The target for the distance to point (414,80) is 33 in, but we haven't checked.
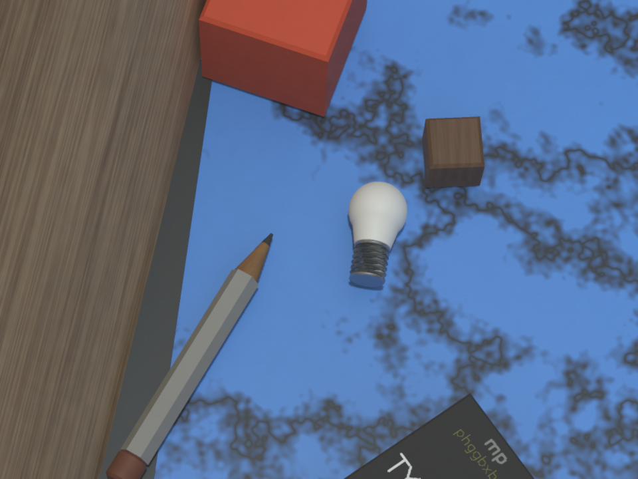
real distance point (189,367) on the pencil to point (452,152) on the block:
4.4 in
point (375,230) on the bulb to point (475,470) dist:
3.5 in
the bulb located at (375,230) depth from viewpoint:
25.5 in
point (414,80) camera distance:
27 in
